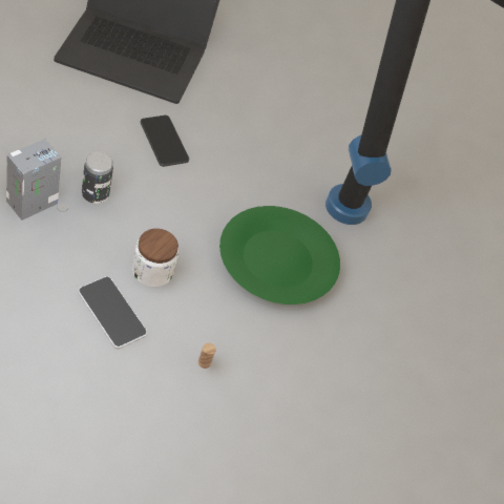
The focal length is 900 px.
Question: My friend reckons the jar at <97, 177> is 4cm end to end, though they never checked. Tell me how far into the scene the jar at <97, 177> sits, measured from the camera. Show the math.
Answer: Physical size ≈ 11.4 cm
Edges: (94, 203), (100, 153)
Size in the image = sqrt((100 - 94)^2 + (203 - 153)^2) = 50 px
Depth = focal length * physical size / size in the image = 900 * 11.4 / 50 = 205.2 cm
